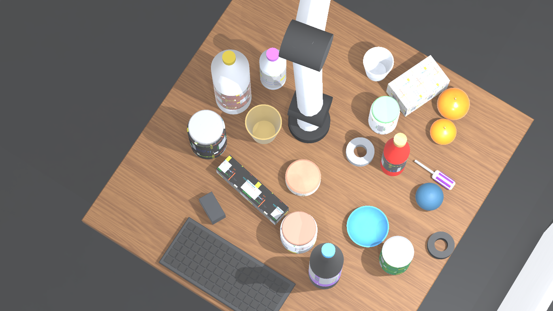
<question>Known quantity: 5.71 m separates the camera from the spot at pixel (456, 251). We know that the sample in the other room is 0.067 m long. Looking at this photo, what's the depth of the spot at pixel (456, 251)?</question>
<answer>5.71 m</answer>
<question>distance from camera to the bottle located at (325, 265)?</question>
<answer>4.19 m</answer>
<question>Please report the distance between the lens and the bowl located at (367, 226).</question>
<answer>4.51 m</answer>
